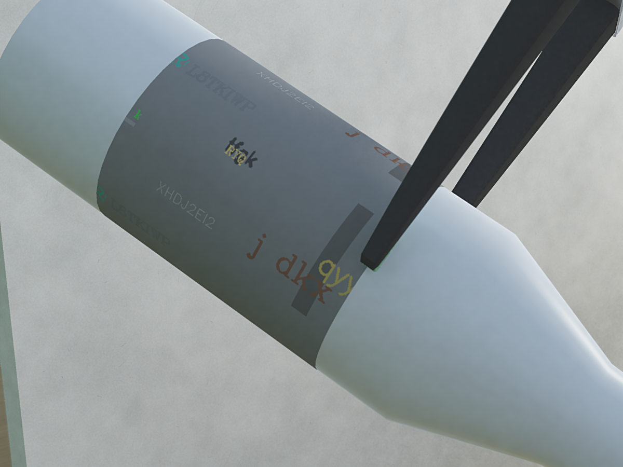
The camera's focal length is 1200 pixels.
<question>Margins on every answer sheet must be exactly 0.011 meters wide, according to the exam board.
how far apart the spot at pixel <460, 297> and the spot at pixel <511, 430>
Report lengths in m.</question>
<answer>Roughly 0.037 meters.</answer>
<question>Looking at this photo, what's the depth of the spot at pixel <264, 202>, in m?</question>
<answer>Roughly 0.303 meters.</answer>
